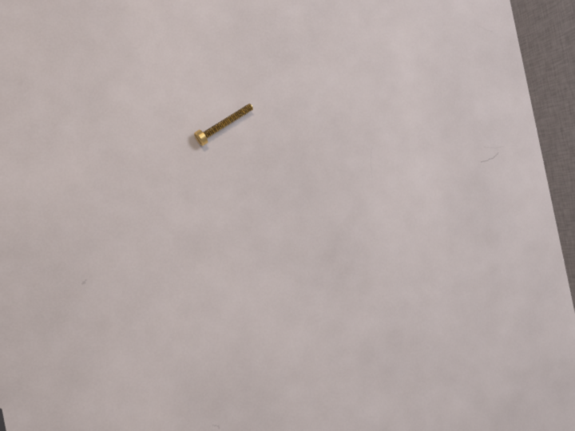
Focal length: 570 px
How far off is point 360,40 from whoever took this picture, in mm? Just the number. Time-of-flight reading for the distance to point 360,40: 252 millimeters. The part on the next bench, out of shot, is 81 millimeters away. 252
